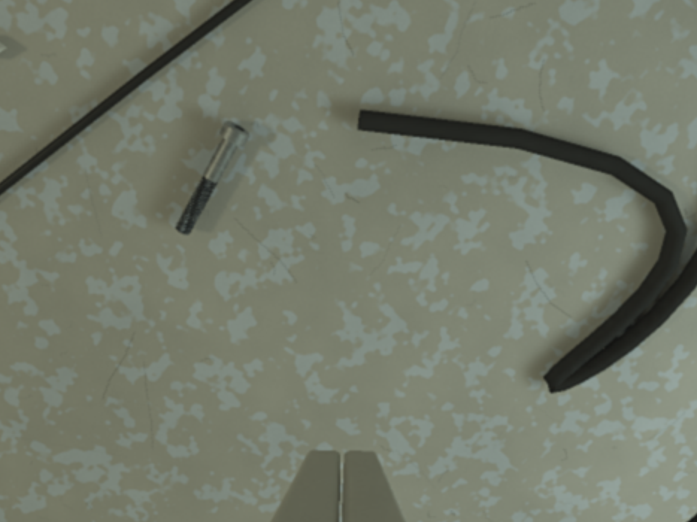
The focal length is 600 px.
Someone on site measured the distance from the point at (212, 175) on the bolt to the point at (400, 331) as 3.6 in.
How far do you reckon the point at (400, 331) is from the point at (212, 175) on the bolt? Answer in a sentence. It comes to 3.6 in.
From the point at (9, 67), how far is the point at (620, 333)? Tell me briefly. 9.3 in
